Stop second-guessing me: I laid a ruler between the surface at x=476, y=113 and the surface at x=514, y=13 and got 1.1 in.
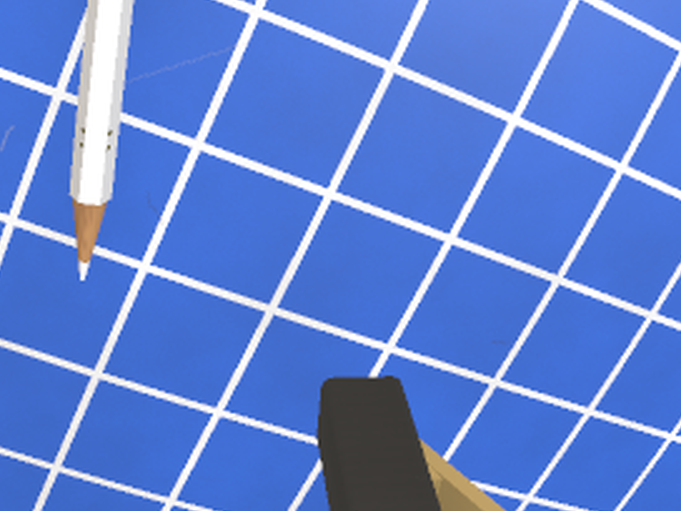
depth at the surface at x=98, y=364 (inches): 10.8
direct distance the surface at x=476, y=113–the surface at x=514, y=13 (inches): 1.1
